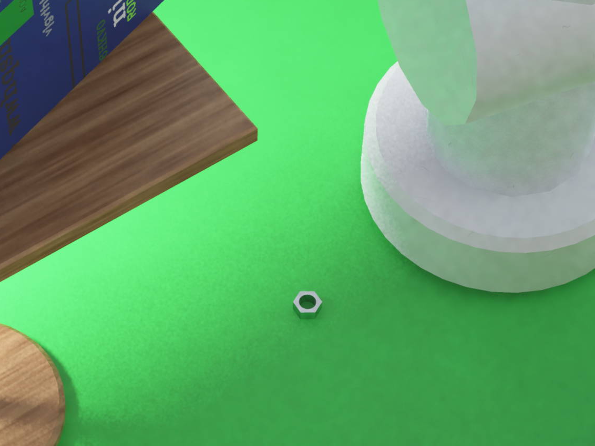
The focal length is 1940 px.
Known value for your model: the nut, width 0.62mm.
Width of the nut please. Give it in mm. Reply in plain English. That 0.62mm doesn't fit this picture. I'd estimate 11mm.
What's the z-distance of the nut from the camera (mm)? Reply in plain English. Roughly 743mm from the viewpoint.
